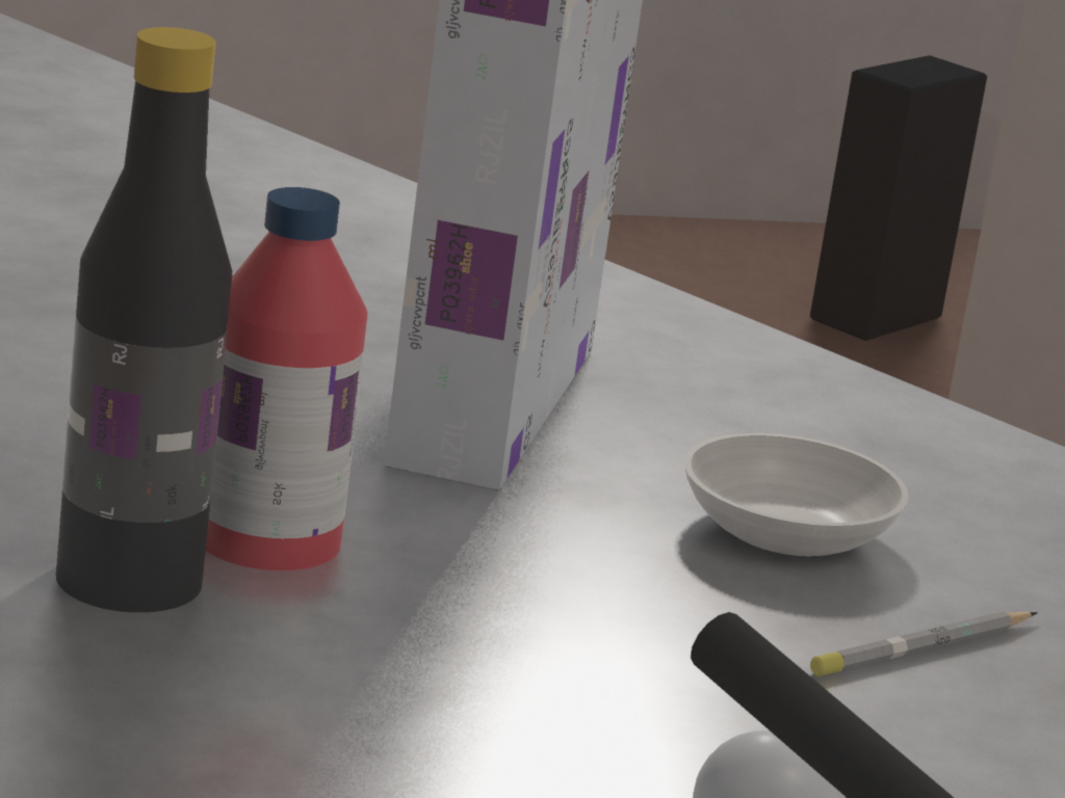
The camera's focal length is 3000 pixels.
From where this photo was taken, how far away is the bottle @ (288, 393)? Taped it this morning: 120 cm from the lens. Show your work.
Distance from the camera ≈ 120.0 cm (given)
No estimate is needed, so the answer is 120.0 cm.
